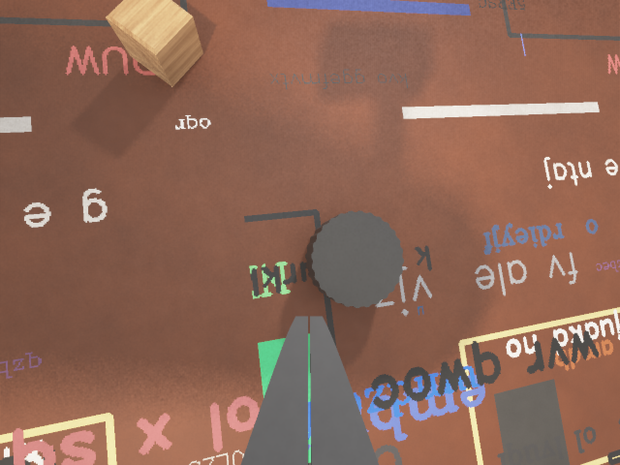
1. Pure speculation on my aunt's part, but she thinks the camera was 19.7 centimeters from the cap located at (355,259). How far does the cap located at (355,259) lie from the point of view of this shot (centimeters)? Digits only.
14.2
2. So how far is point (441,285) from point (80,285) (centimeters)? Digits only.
20.1
